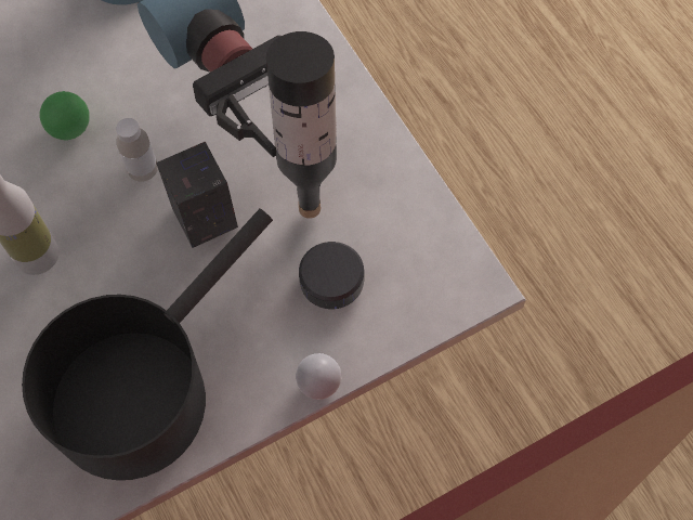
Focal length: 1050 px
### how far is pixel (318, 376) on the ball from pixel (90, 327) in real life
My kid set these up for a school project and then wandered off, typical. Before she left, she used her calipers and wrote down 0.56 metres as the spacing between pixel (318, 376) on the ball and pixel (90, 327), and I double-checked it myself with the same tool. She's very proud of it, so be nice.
0.56 metres

